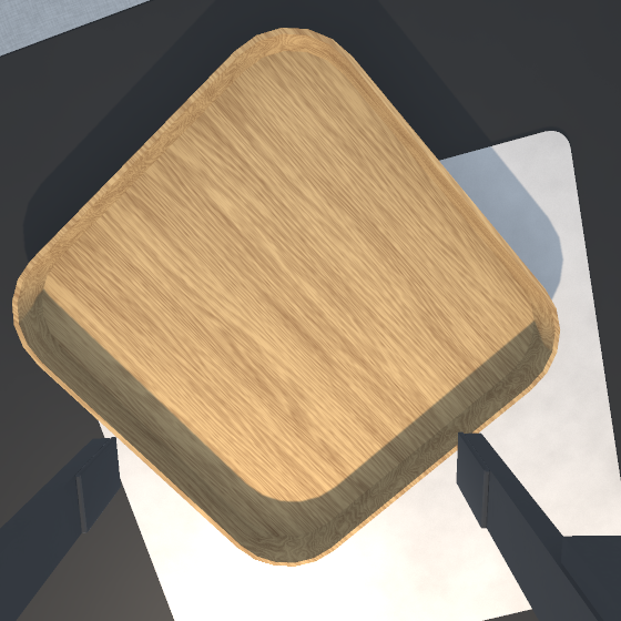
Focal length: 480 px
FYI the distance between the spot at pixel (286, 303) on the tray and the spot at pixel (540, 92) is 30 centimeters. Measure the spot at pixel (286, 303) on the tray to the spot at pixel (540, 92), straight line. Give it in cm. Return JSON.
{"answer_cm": 30}
